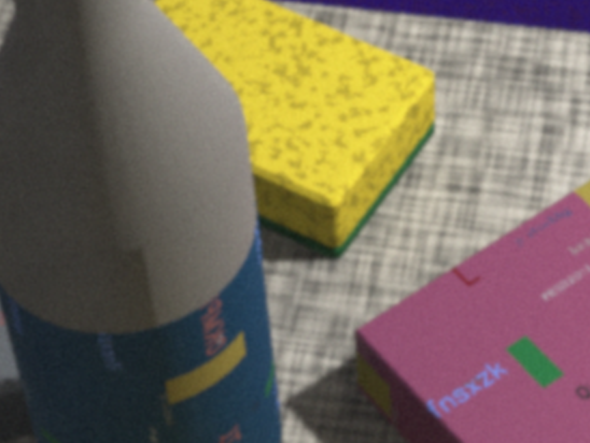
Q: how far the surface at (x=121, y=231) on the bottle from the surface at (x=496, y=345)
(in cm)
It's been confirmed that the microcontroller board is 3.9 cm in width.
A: 19.7 cm
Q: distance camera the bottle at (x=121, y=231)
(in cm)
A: 62.2 cm
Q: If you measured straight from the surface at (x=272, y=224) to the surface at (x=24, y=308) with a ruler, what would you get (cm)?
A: 20.8 cm
